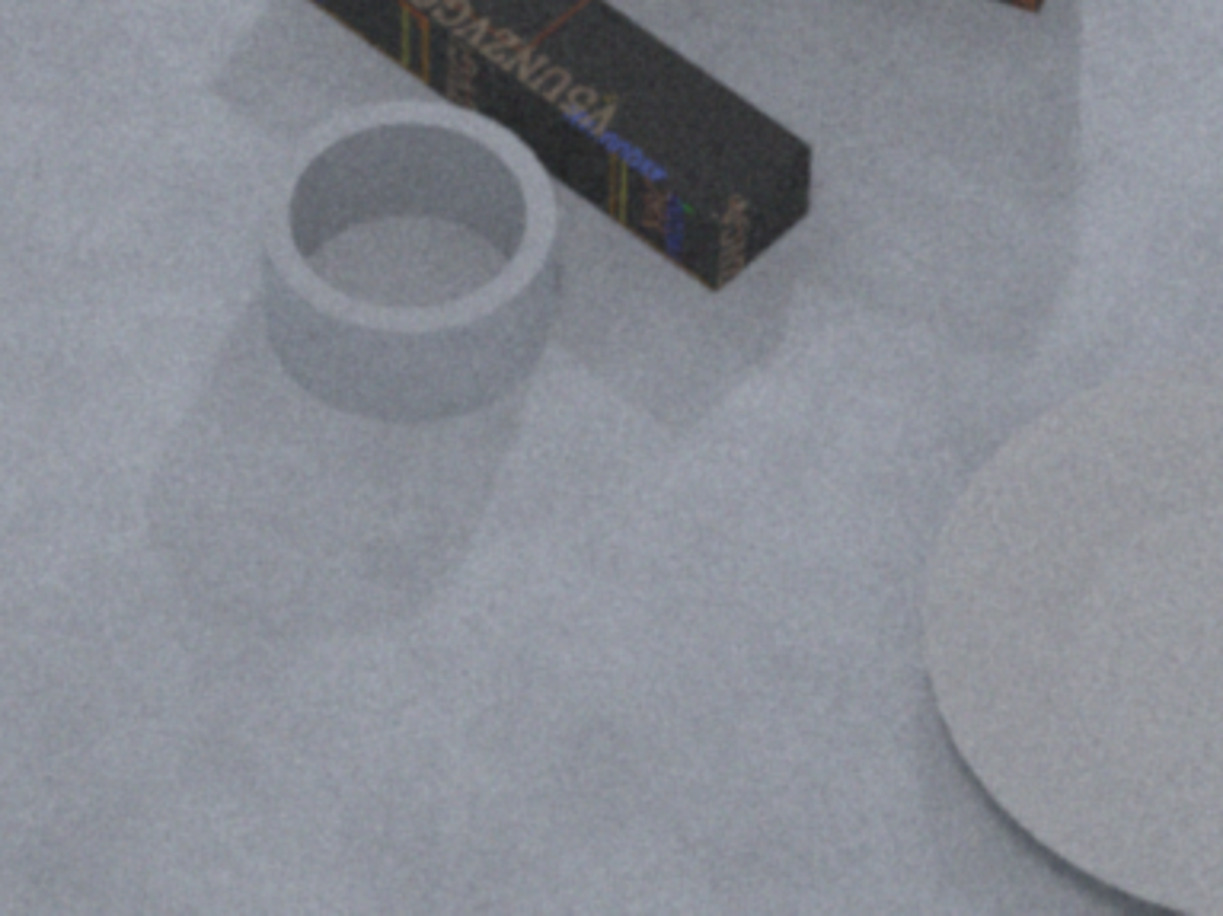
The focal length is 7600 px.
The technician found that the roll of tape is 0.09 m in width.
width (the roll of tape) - 0.09 m.
